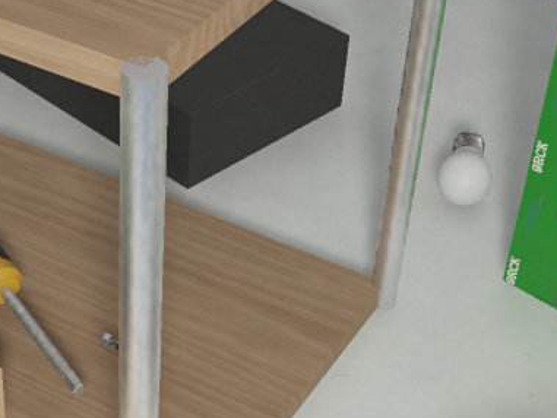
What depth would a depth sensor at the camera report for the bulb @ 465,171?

about 706 mm

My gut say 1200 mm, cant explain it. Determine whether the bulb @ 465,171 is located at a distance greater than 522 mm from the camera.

yep

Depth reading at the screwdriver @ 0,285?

about 599 mm

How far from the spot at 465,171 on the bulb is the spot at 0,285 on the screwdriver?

about 255 mm

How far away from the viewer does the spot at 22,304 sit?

about 591 mm

